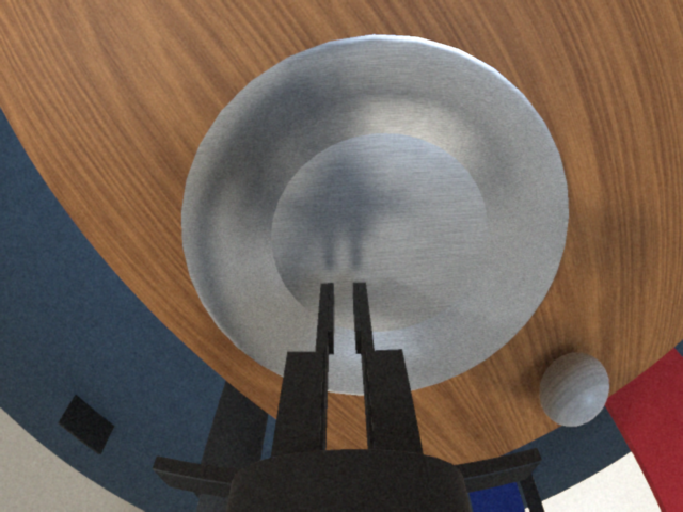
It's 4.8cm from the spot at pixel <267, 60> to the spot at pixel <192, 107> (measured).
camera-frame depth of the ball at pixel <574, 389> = 20cm
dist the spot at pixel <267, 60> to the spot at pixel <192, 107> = 4.8cm
